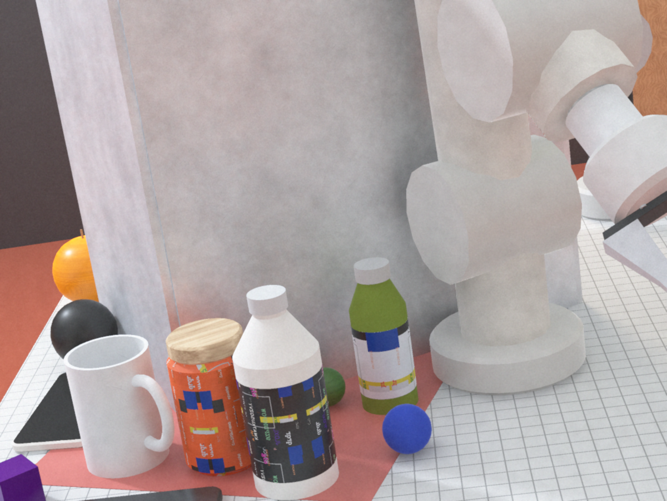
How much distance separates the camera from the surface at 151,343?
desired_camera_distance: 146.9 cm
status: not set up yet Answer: Roughly 125.3 cm from the viewpoint.
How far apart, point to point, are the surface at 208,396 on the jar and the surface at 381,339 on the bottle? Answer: Somewhere around 16 cm.
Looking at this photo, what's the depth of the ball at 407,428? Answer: I'd estimate 107.6 cm.
